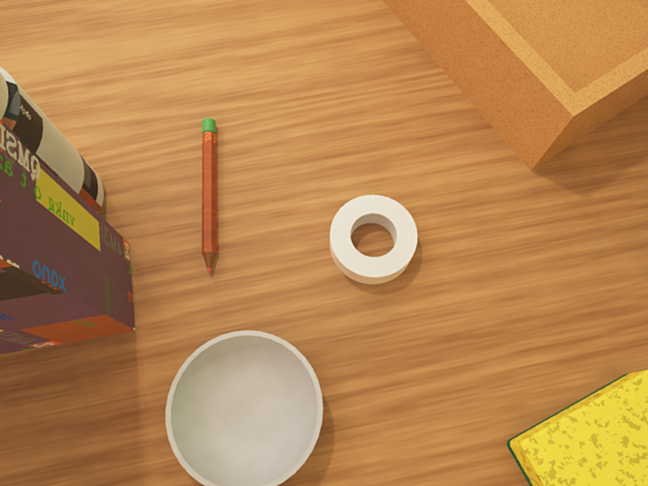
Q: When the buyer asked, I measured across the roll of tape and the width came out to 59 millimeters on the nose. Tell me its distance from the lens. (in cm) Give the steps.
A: True span = 5.9 cm (given)
Edge pixels: (330, 239), (416, 239)
Span in the image = 416 - 330 = 86 px
Focal length ≈ 550 px
Distance from the camera = focal length × true span / span in the image = 550 × 5.9 / 86 = 37.7 cm
